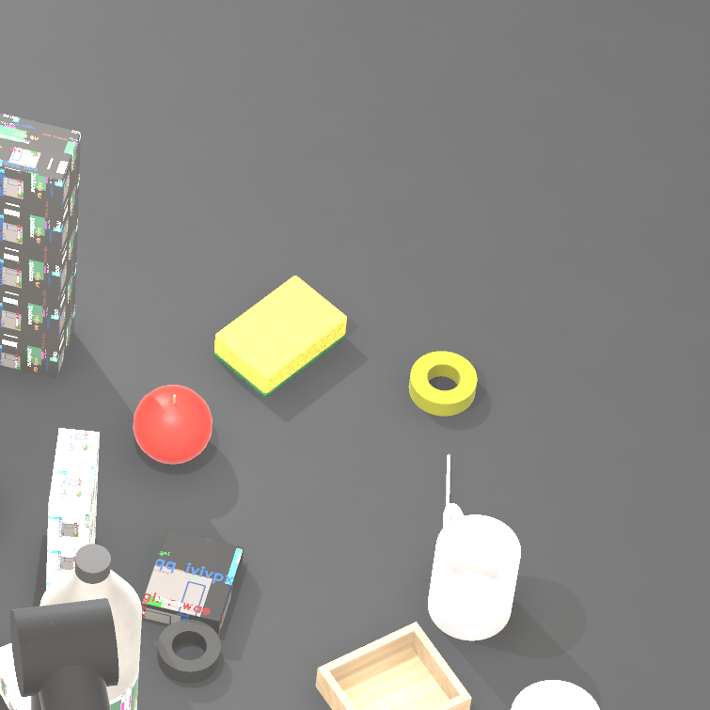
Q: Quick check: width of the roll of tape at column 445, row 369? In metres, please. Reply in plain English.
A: Roughly 0.06 m.
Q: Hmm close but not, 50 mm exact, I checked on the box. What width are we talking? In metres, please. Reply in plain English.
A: 0.05 m wide.
